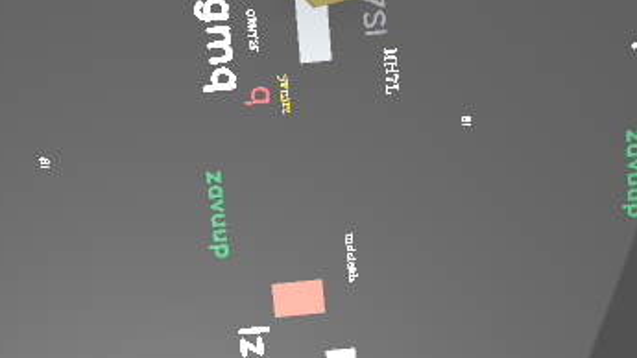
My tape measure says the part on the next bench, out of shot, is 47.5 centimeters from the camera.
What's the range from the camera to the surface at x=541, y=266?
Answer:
~40.2 centimeters
